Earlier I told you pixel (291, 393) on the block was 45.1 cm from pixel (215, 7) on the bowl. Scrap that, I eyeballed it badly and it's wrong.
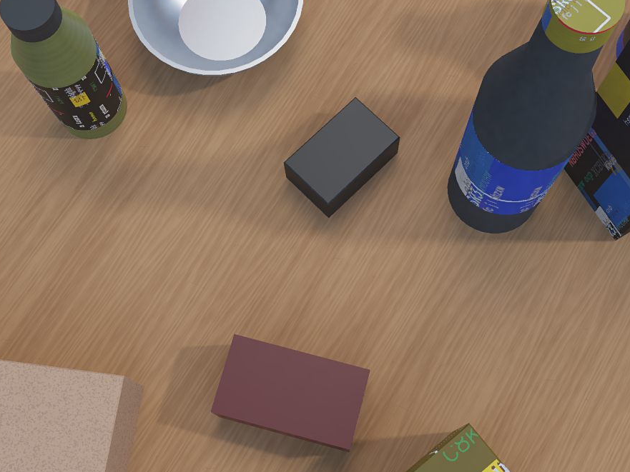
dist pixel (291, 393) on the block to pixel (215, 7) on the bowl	28 cm
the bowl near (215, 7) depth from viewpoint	60.7 cm
